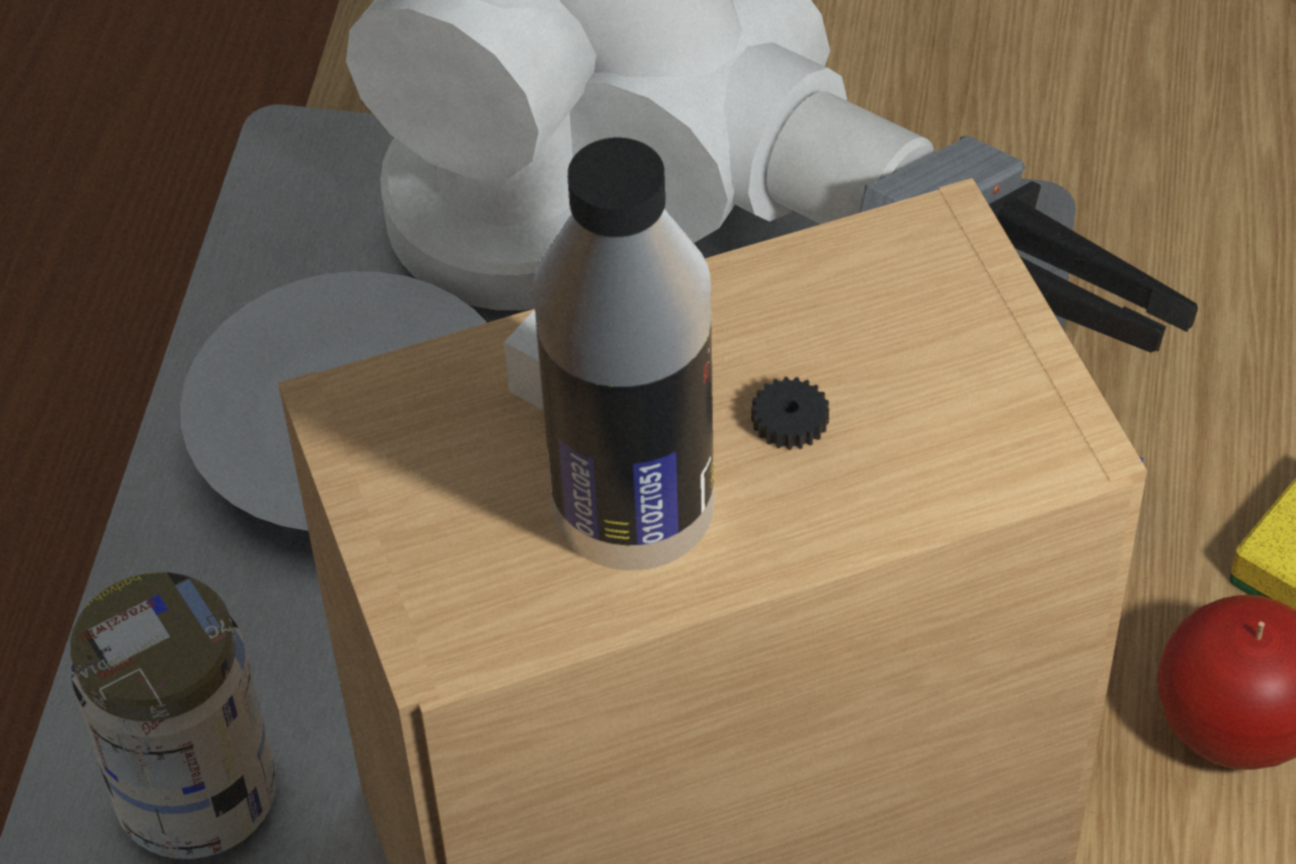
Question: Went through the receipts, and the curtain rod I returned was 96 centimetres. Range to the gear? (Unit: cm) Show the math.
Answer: Physical size: about 2.8 cm
Edge pixels: (751, 413), (828, 413)
Apparent size = 828 - 751 = 77 px
Focal length: about 2880 px
Depth = focal length * physical size / apparent size = 2880 * 2.8 / 77 = 104.7 cm
